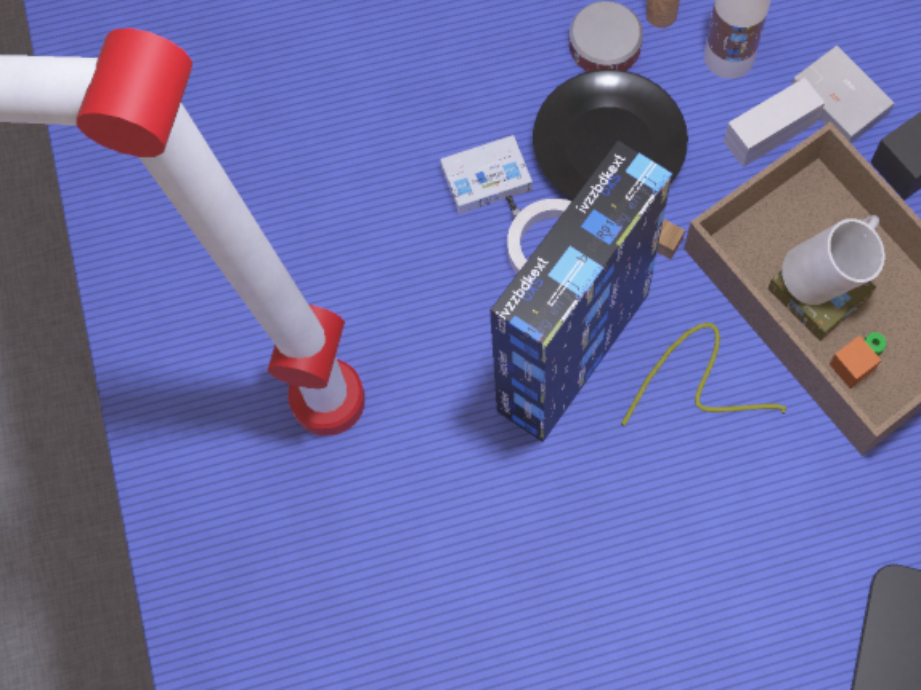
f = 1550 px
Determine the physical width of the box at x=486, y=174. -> ~0.09 metres.
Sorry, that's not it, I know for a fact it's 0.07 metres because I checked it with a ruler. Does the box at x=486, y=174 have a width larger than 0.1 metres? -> No.
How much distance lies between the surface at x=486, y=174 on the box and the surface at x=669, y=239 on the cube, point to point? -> ~0.17 metres.
